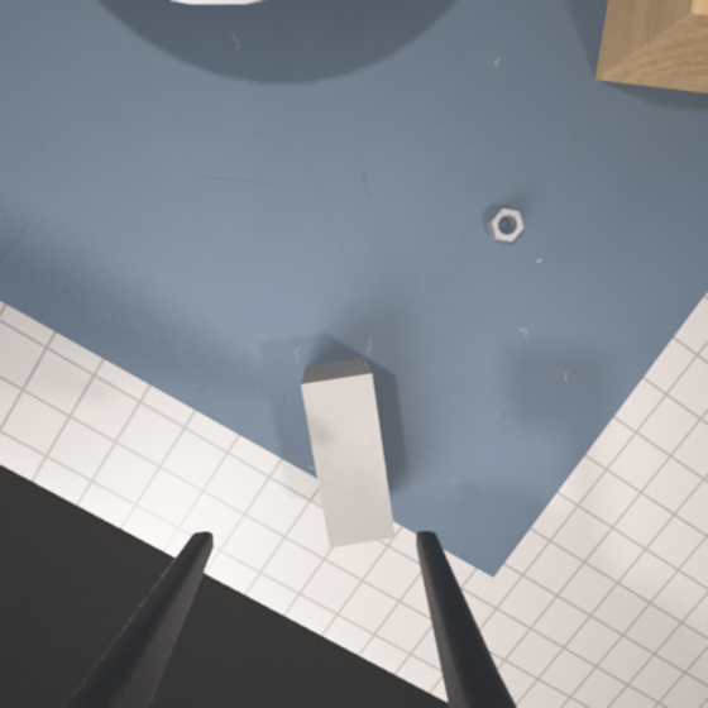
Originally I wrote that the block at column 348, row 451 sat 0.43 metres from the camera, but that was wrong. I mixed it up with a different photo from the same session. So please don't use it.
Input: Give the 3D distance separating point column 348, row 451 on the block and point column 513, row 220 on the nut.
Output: 0.125 metres
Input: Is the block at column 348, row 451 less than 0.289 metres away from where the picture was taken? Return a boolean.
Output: true
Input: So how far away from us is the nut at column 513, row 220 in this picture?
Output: 0.206 metres
